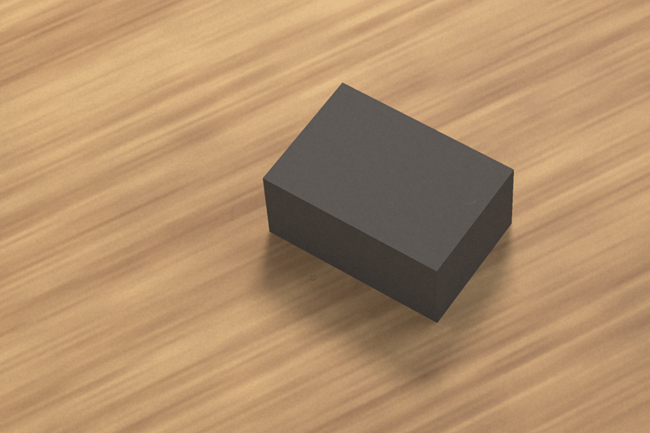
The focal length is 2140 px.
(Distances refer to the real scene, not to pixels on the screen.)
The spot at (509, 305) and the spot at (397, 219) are 47 mm apart.
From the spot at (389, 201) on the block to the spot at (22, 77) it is 149 mm.
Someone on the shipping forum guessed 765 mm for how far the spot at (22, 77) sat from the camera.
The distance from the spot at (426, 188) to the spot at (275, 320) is 63 mm.
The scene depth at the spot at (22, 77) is 728 mm.
